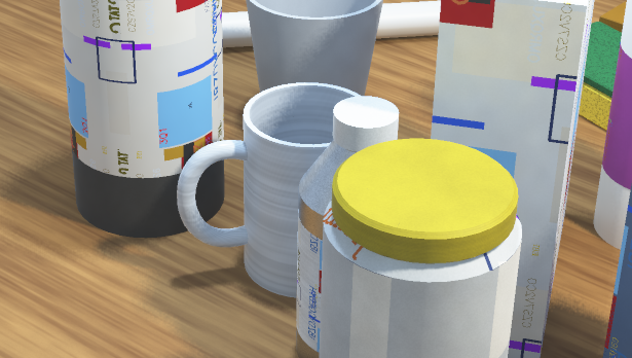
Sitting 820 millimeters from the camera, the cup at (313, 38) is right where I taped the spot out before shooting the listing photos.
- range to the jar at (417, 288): 545 millimeters
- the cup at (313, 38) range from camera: 820 millimeters
